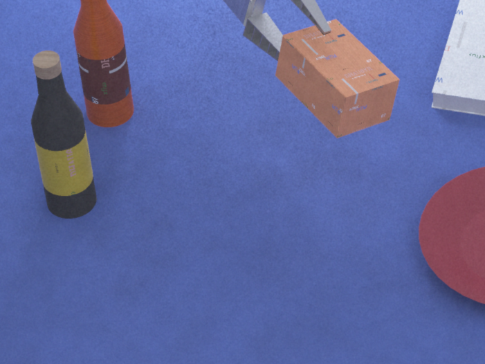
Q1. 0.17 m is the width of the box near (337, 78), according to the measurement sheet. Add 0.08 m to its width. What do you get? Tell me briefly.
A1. Going by the figure you gave, it's 0.25 m.

